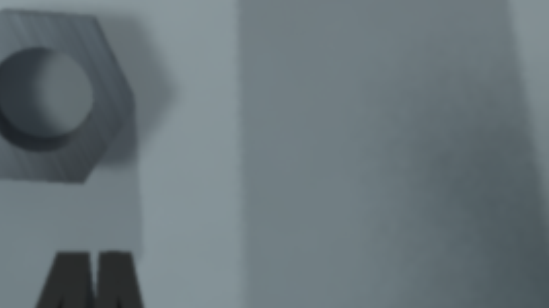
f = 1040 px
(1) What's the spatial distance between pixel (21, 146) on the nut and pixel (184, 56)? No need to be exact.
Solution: Approx. 2 inches
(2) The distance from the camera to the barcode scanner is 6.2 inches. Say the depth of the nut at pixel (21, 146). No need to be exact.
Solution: Approx. 10 inches
